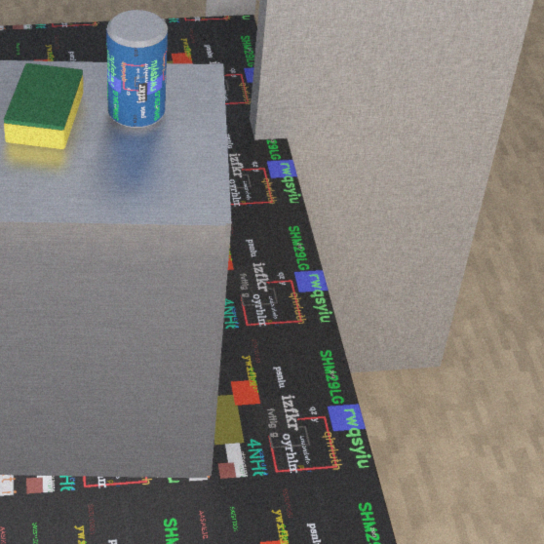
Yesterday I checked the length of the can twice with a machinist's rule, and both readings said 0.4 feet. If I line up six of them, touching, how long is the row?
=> 2.4 feet
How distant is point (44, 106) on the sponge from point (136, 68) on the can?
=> 0.3 feet
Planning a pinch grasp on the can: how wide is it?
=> 0.2 feet
